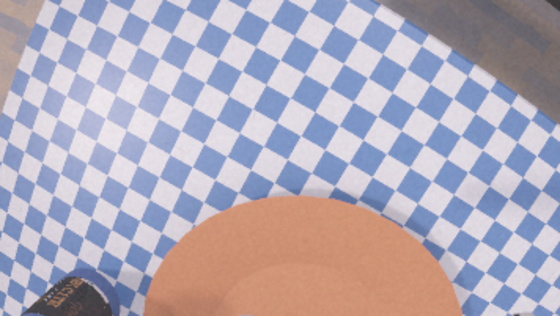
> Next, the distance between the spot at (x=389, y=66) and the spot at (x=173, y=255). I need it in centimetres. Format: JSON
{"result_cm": 18}
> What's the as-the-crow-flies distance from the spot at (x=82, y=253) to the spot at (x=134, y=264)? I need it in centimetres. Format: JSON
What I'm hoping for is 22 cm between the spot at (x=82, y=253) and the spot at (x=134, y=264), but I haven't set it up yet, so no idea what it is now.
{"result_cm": 4}
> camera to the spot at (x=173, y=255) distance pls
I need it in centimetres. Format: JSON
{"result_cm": 31}
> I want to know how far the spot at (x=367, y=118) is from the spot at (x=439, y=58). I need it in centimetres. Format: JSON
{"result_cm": 6}
